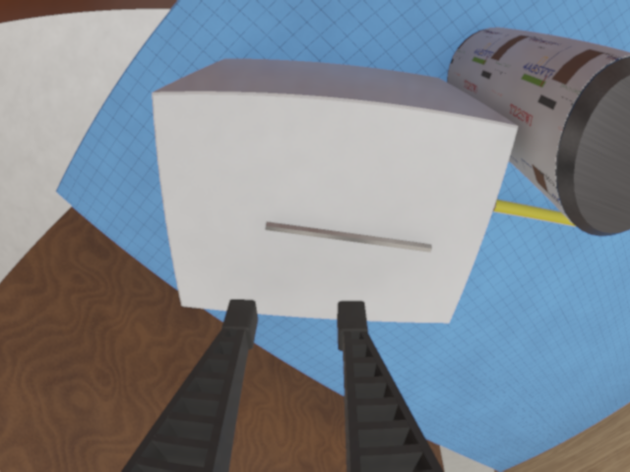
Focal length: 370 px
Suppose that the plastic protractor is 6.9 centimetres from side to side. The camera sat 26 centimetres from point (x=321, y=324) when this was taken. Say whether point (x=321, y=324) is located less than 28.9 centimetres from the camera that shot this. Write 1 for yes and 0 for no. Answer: 1
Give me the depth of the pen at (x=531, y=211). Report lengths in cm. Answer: 19.6
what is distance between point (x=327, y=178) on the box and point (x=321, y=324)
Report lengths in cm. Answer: 17.5
